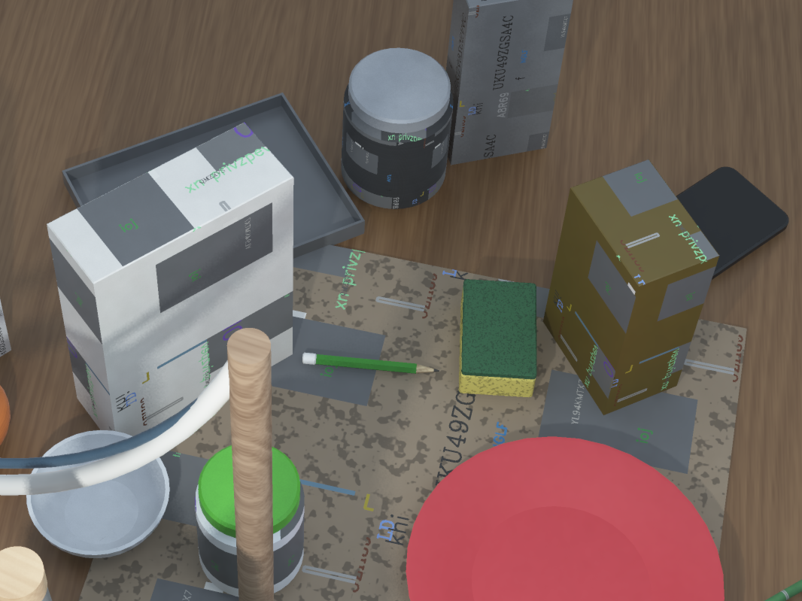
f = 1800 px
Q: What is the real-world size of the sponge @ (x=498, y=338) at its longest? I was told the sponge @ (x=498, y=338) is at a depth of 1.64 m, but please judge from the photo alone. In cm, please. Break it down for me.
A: Depth: about 135.5 cm
Edges: (497, 395), (500, 281)
Span in pixels = sqrt((500 - 497)^2 + (395 - 281)^2) = 114 px
True span = depth * span in pixels / focal length = 135.5 * 114 / 1800 = 8.6 cm
